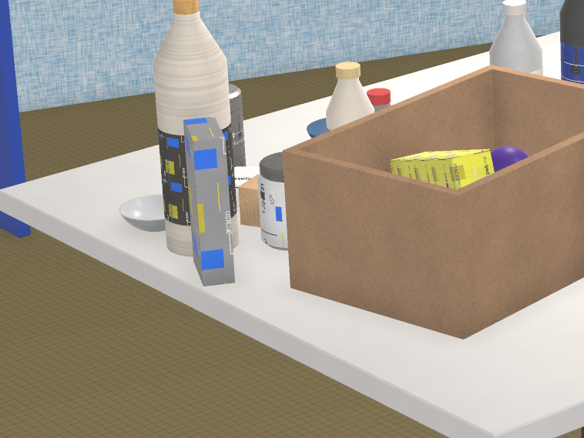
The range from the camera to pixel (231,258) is 3.2 meters.
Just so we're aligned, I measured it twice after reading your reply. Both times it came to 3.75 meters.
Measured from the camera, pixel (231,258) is 3.75 meters away.
